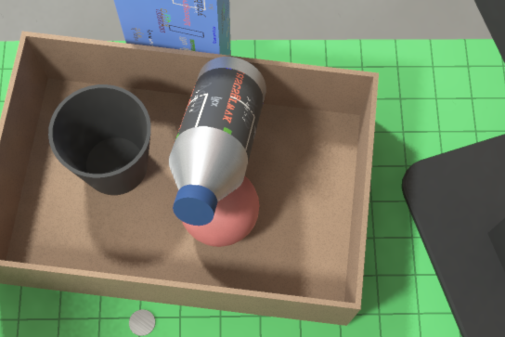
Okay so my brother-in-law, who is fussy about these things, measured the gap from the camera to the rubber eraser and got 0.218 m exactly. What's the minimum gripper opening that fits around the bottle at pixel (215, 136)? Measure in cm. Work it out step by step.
Depth ~ 54.4 cm
Edge pixels: (179, 129), (249, 153)
Size in pixels = sqrt((249 - 179)**2 + (153 - 129)**2) = 74 px
Focal length ~ 720 px
Actual size = depth * size in pixels / focal length = 54.4 * 74 / 720 = 5.6 cm
